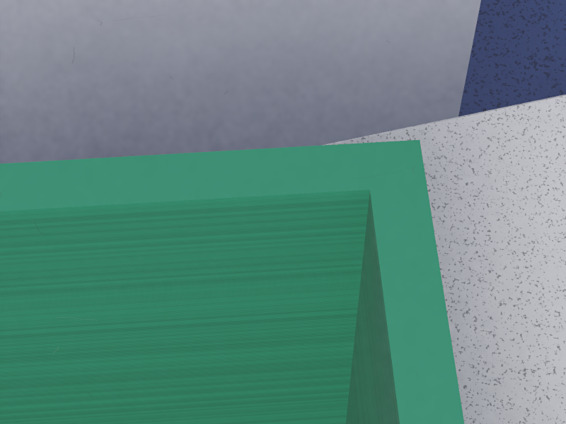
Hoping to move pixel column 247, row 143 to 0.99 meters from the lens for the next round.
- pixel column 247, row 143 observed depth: 1.057 meters.
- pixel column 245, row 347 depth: 0.353 meters.
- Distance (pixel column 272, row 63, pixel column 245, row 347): 0.642 meters.
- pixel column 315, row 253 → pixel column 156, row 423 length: 0.111 meters.
